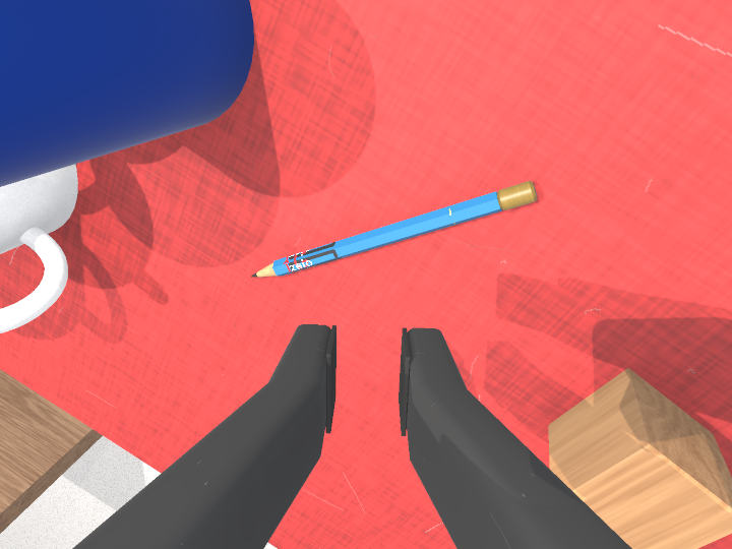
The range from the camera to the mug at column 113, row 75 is 13.8 cm.
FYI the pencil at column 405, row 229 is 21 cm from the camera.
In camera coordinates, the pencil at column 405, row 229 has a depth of 21 cm.
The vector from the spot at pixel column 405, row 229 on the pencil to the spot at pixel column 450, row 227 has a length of 1.9 cm.
